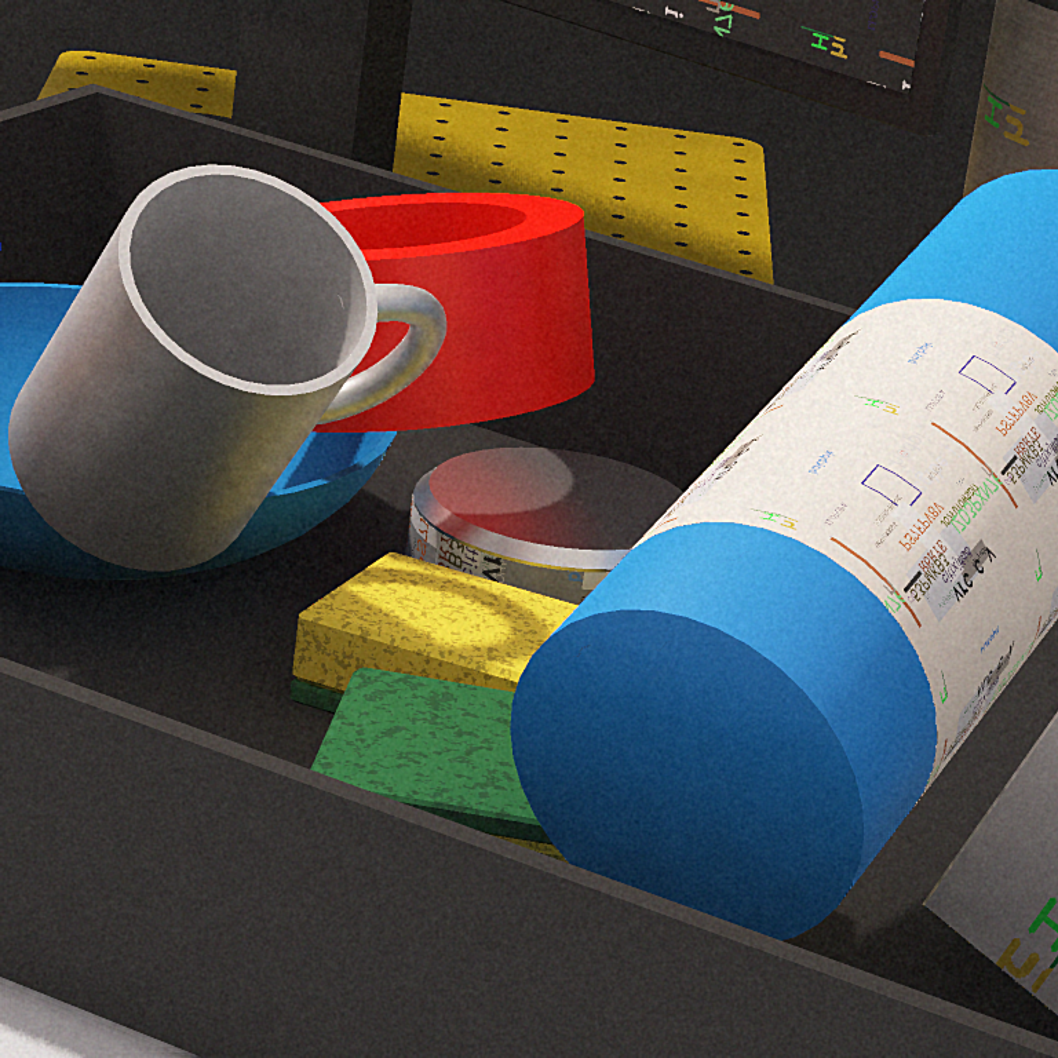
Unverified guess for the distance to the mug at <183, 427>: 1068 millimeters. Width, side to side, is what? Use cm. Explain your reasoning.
Distance ~ 106.6 cm
Edges: (84, 283), (294, 453)
Span in pixels = sqrt((294 - 84)**2 + (453 - 283)**2) = 270 px
Focal length ~ 4170 px
Real span = distance * span in pixels / focal length = 106.6 * 270 / 4170 = 6.9 cm
